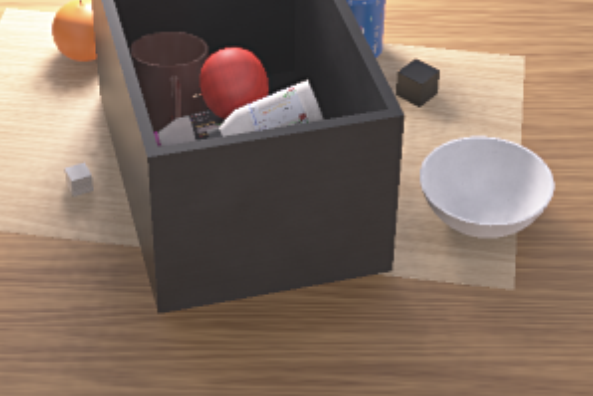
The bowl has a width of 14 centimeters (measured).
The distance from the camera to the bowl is 167 centimeters.
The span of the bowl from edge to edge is 14 centimeters.
